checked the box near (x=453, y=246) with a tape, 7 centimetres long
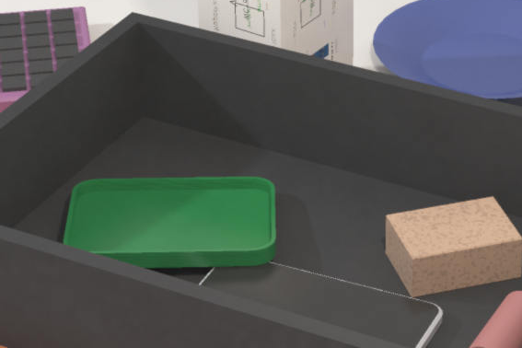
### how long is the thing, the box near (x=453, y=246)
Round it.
7 centimetres

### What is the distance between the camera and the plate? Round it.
around 123 centimetres

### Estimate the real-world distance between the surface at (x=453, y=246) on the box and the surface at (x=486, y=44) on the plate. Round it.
around 27 centimetres

